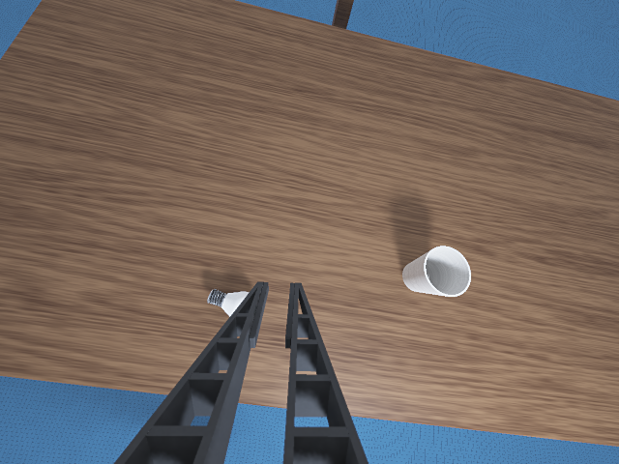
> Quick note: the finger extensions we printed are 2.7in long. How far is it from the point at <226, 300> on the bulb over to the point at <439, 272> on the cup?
15.5in
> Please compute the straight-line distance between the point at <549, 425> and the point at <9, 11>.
118.2in
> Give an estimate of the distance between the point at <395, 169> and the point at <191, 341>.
21.1in
